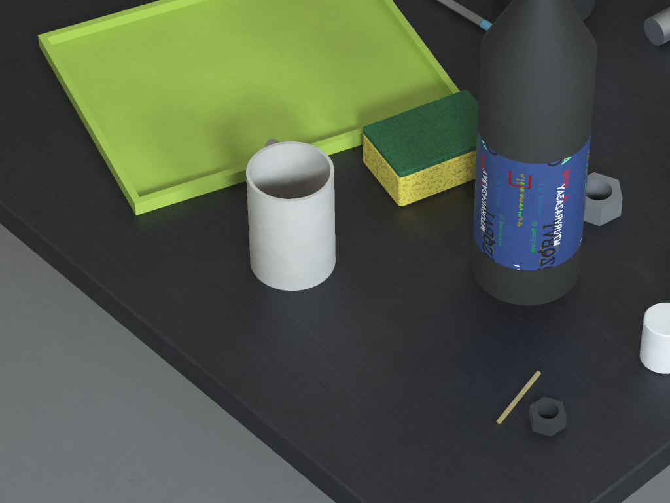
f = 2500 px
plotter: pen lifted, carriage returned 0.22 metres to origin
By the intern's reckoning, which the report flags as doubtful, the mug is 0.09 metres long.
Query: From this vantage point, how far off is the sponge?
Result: approx. 2.1 metres
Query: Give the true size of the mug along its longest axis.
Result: approx. 0.12 metres
